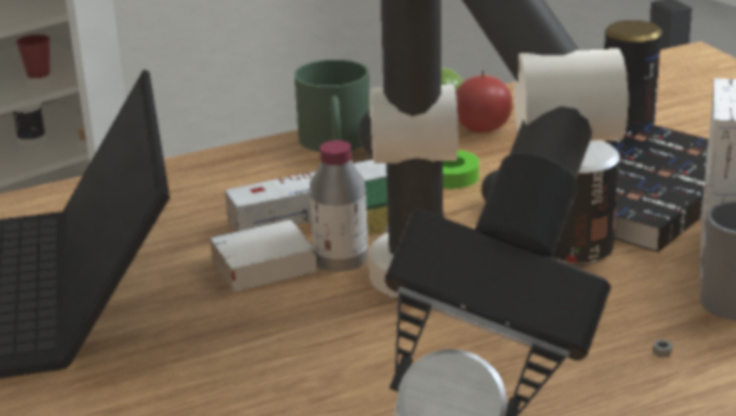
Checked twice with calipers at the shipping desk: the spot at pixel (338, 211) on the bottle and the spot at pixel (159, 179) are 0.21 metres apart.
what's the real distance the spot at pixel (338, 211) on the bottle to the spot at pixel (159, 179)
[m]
0.21 metres
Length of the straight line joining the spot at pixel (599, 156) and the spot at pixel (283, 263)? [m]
0.33 metres
